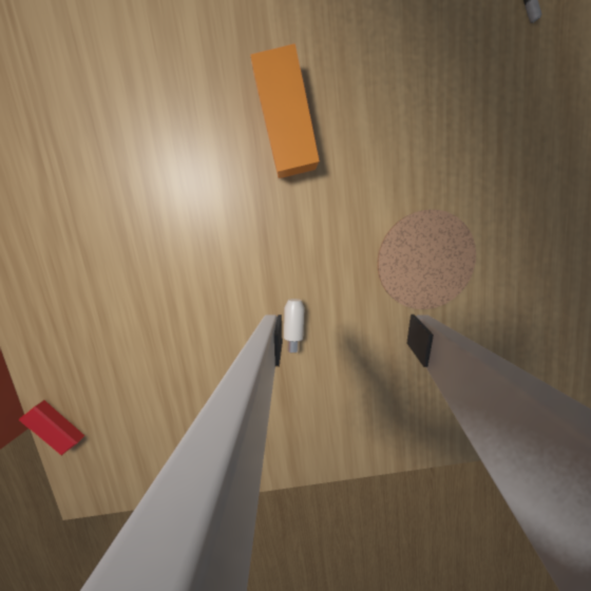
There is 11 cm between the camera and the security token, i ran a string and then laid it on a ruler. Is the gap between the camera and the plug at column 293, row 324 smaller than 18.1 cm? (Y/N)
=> N
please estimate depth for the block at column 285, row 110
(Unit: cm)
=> 20.3 cm
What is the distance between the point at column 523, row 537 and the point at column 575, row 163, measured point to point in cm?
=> 190.5 cm
